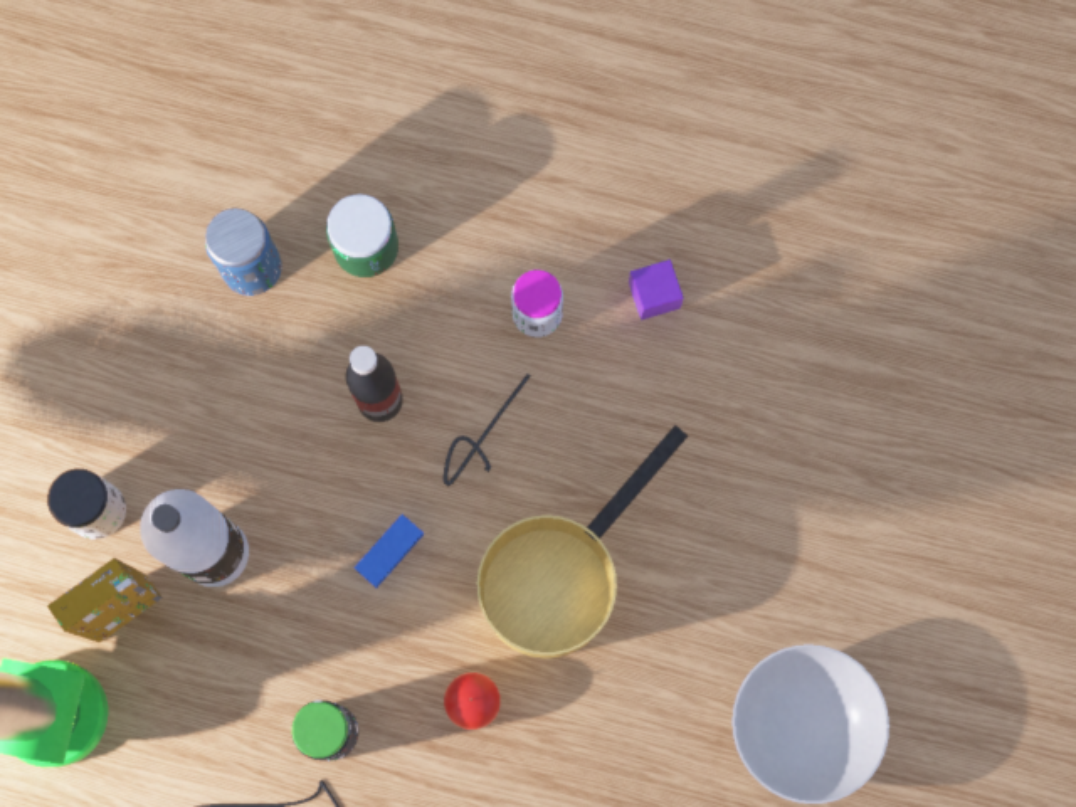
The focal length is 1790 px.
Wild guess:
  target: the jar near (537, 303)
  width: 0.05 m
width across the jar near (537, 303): 0.06 m
